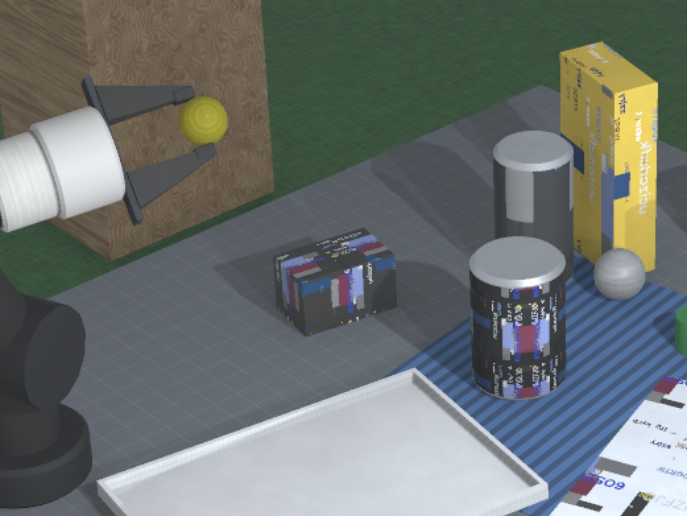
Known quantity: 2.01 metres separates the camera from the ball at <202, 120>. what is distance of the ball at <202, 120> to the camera From what you told me, 2.01 metres.
